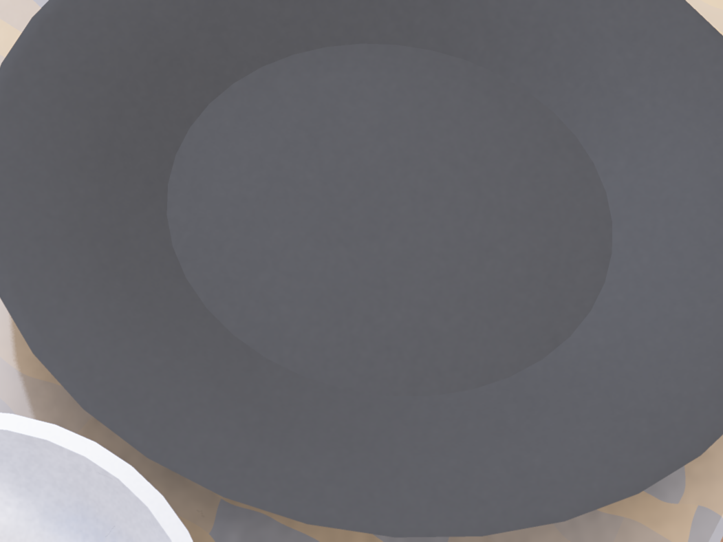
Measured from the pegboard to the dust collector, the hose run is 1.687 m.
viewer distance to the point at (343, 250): 0.273 m.
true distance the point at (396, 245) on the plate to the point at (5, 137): 0.081 m.
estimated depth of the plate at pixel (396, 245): 0.275 m.
